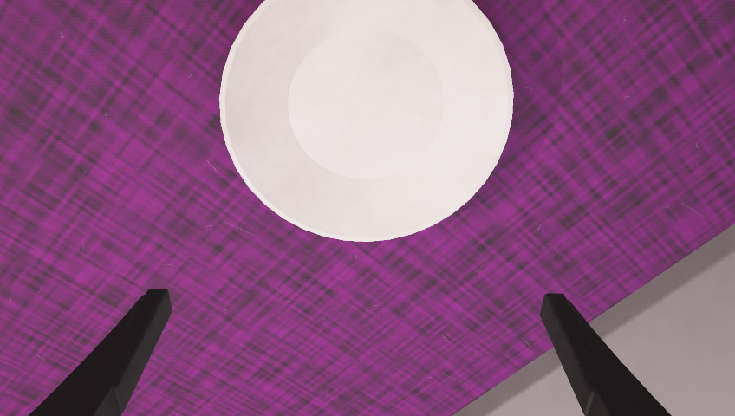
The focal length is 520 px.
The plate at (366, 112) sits 32.2 cm from the camera.
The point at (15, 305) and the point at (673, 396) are 65.5 cm apart.
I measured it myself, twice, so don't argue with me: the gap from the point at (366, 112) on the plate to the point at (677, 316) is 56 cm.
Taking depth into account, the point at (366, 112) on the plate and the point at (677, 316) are 56 cm apart.
